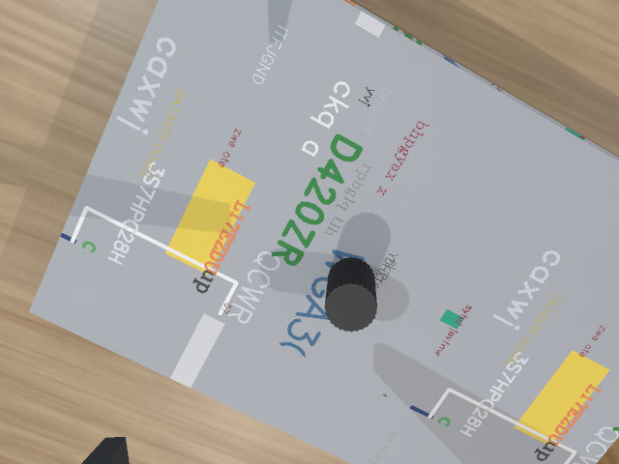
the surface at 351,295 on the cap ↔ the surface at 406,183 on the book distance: 1.7 inches
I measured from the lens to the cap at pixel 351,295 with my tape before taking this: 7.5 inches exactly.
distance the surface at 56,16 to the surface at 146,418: 6.9 inches
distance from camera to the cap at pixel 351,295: 7.5 inches
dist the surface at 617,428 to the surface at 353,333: 4.5 inches
